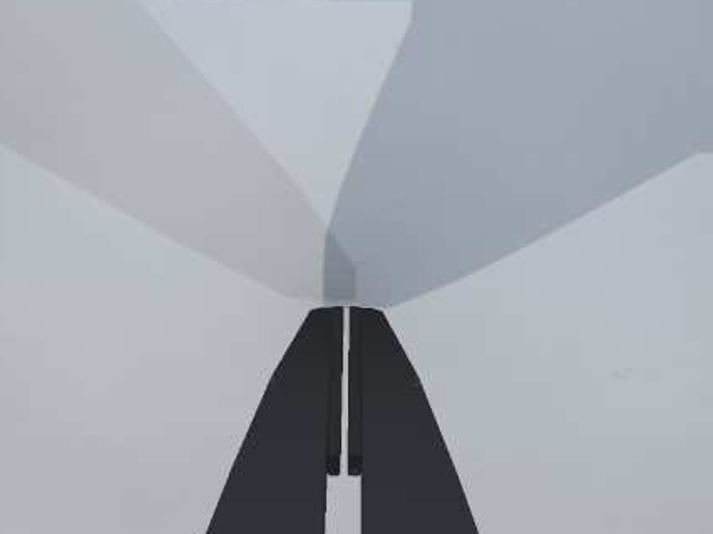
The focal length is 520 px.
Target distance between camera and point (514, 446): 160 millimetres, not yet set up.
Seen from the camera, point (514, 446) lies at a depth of 129 millimetres.
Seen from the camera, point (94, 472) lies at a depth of 138 millimetres.
